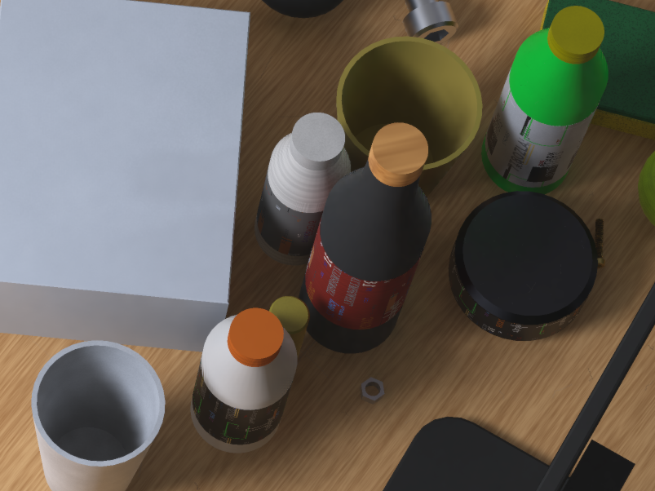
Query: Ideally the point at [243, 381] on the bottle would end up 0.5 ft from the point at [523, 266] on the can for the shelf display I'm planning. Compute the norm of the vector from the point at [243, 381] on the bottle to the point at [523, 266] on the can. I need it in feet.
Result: About 0.7 ft.
